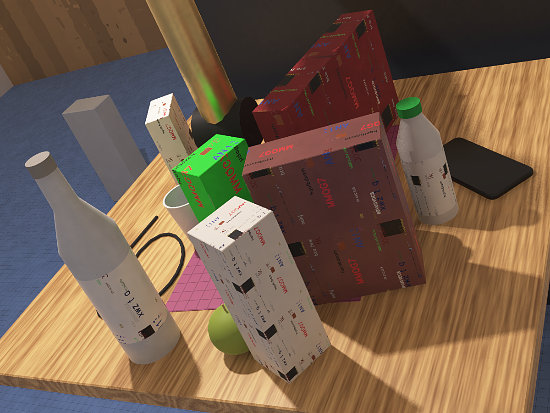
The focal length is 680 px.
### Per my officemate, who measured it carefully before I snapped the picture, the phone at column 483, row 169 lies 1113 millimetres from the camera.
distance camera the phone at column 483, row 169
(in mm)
1113 millimetres

